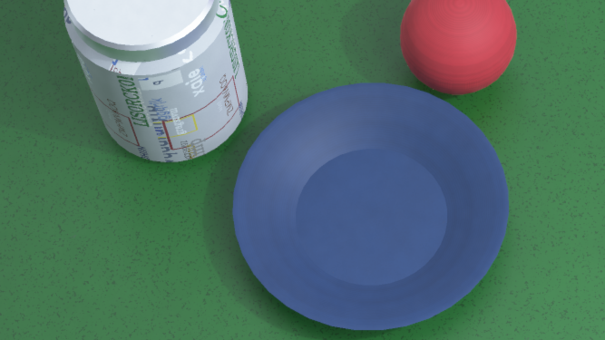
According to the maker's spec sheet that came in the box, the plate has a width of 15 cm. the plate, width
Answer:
15 cm
